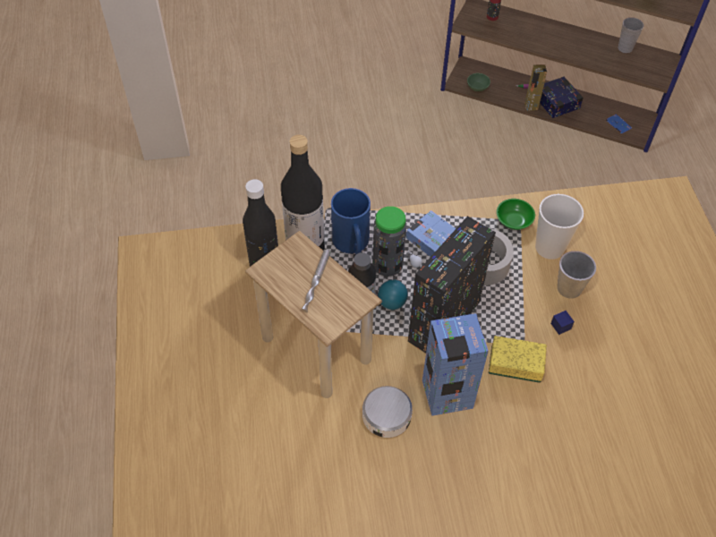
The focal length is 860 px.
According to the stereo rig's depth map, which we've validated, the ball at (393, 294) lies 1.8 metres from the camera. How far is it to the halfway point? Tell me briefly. That would be 0.9 metres.
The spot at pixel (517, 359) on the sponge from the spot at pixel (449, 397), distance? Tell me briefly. I get 0.18 metres.
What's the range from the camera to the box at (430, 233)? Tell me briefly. The camera is 1.93 metres from the box at (430, 233).
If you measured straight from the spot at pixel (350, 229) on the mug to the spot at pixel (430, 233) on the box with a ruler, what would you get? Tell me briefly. I get 0.19 metres.
